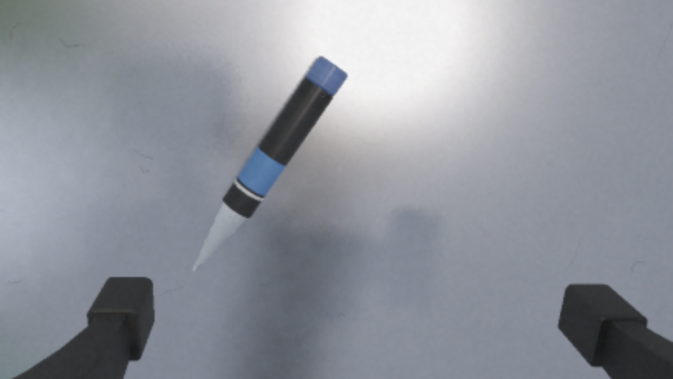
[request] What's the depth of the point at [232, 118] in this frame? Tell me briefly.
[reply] Somewhere near 256mm.
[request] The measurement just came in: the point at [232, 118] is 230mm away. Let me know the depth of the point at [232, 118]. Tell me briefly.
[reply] The stated value is 230mm.
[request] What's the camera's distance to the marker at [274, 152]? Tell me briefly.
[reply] That's 220mm.
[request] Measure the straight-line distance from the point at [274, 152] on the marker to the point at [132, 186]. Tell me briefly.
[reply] 64mm
